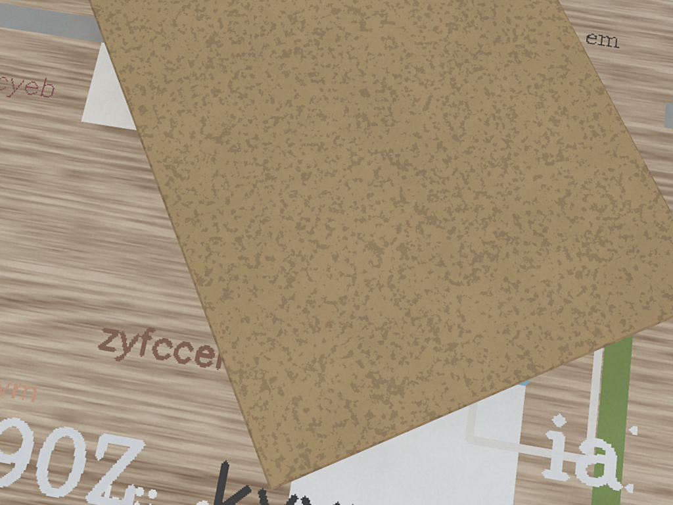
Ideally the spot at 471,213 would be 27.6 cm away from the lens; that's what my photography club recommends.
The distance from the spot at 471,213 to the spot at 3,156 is 16.9 cm.
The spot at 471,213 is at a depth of 19.8 cm.
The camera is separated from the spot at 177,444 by 21.1 cm.
